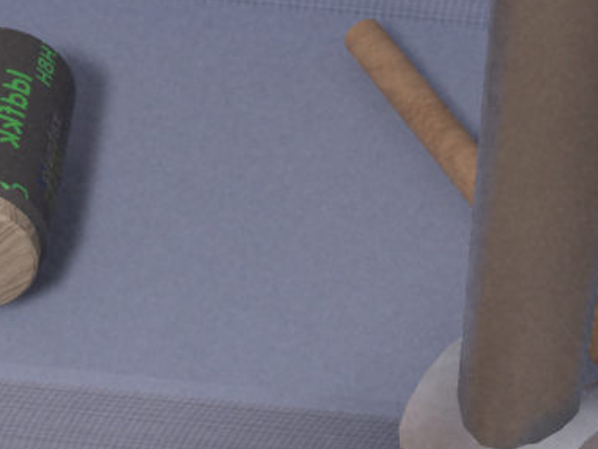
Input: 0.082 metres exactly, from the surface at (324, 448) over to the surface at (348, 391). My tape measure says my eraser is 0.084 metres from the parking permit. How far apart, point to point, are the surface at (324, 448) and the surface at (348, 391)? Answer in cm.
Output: 8.2
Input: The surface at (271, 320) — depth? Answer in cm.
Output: 112
